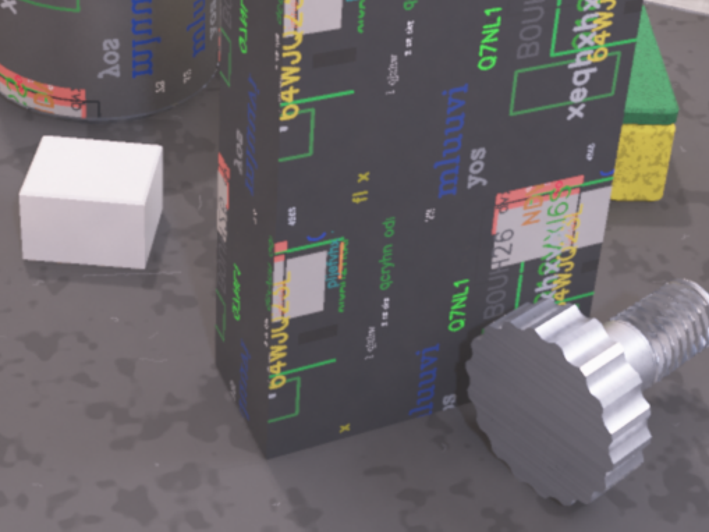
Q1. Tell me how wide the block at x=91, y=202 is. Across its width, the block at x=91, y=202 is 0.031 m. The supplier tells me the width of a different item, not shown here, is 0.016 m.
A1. 0.031 m

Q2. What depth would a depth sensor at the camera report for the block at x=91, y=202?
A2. Roughly 0.368 m

